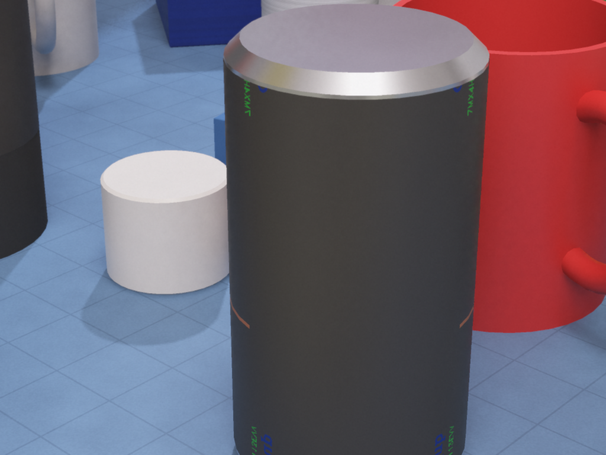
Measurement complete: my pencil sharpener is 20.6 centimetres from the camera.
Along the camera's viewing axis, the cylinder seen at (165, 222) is 44.3 centimetres out.
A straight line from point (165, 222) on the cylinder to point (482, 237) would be 10.7 centimetres long.
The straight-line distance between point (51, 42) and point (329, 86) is 37 centimetres.
